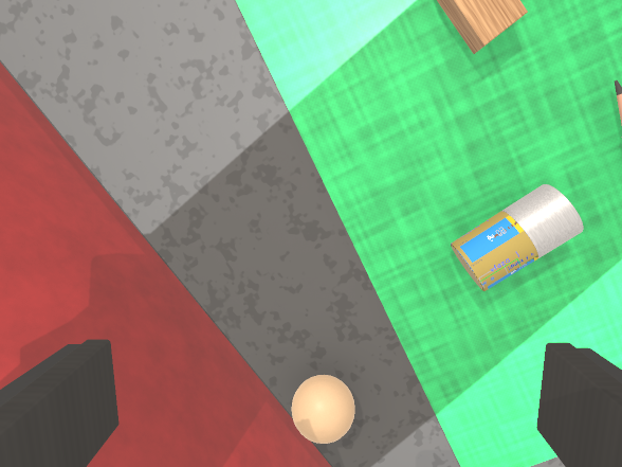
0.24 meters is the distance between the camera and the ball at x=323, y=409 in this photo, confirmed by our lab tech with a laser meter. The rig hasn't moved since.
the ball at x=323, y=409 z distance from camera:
0.24 meters
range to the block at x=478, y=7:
0.208 meters
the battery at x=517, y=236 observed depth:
0.216 meters
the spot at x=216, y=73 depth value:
0.245 meters
